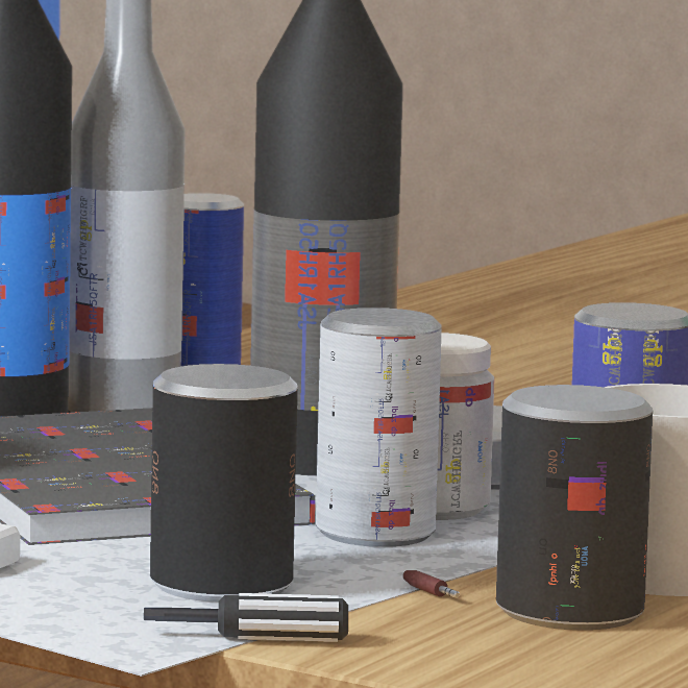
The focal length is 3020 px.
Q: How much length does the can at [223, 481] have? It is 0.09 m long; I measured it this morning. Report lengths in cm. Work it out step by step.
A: True size = 9.0 cm, as given
No estimate is needed, so the answer is 9.0 cm.
